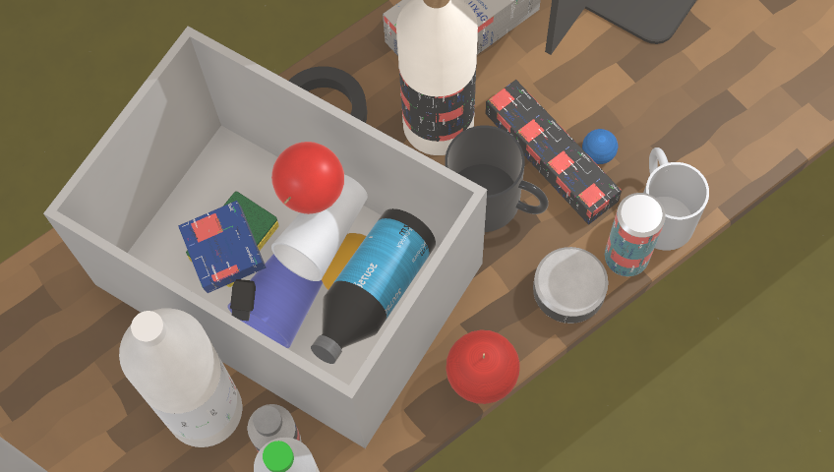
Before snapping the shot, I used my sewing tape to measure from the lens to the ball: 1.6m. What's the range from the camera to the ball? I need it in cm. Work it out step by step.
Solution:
Distance = 160.0 cm (your figure)
No estimate is needed, so the answer is 160.0 cm.
